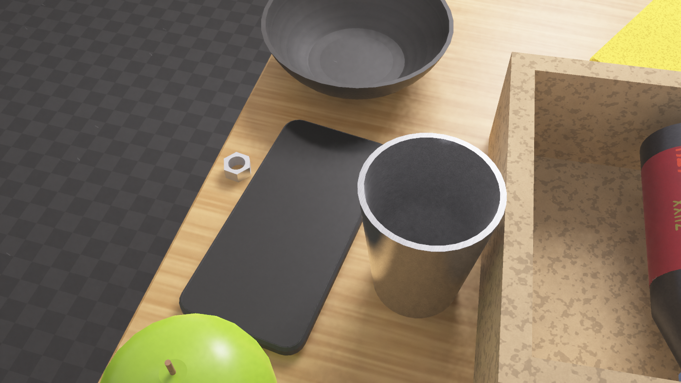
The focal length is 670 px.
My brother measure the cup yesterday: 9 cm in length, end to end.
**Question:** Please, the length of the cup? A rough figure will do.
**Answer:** 9 cm

